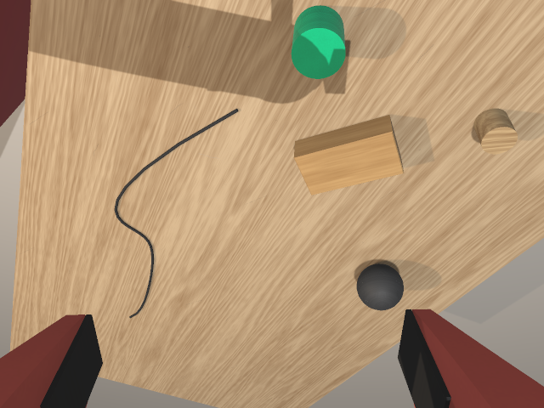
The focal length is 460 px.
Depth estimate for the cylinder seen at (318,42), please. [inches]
13
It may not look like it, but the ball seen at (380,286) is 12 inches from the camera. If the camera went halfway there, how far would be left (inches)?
6
